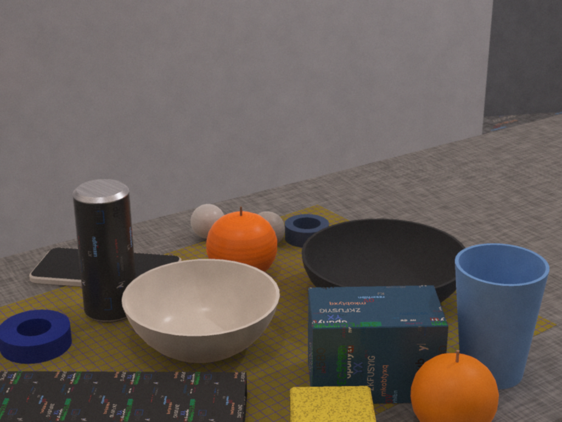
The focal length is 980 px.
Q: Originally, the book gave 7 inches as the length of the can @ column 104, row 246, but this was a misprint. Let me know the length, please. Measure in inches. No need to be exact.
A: Roughly 6 inches
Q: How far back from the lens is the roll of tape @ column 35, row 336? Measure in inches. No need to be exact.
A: Roughly 36 inches
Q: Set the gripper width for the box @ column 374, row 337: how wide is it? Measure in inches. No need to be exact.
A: Roughly 5 inches
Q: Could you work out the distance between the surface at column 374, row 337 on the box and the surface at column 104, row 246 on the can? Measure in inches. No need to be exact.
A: Roughly 11 inches
